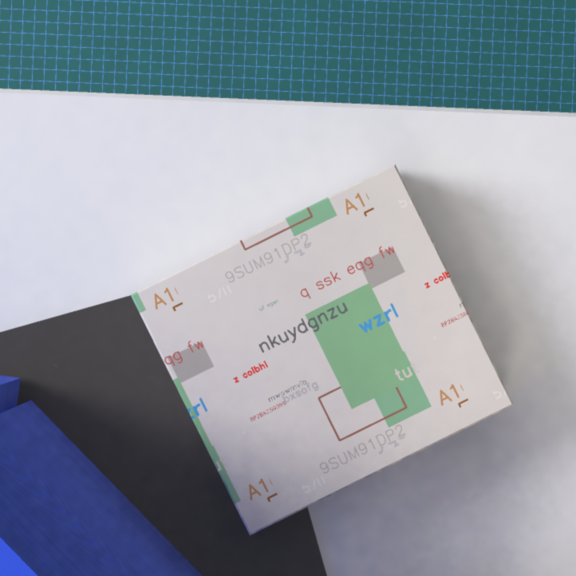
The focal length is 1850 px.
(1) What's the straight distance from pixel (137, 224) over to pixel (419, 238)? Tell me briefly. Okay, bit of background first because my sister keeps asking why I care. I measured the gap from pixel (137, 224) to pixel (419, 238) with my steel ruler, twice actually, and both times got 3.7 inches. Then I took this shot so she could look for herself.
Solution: 3.7 inches, going by the figure you gave.
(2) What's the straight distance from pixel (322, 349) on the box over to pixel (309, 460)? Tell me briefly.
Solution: Straight line: 1.4 inches.
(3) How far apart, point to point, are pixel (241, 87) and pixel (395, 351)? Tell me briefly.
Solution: Straight line: 26.7 inches.
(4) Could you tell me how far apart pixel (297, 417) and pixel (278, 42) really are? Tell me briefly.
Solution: 27.1 inches
